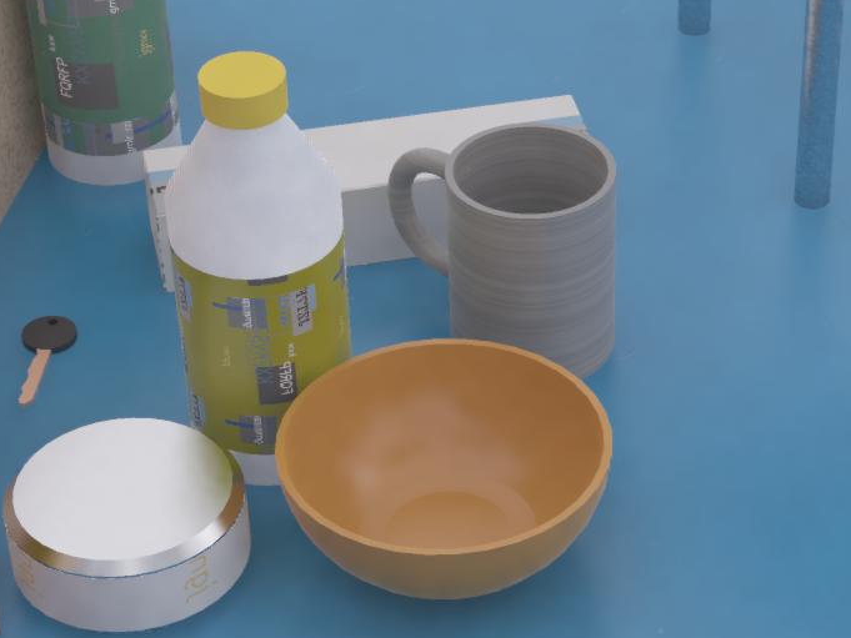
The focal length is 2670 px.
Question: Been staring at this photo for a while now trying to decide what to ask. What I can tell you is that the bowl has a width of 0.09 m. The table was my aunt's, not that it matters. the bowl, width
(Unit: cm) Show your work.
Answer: Actual span = 9.0 cm (given)
There's nothing to calculate: the width is 9.0 cm.
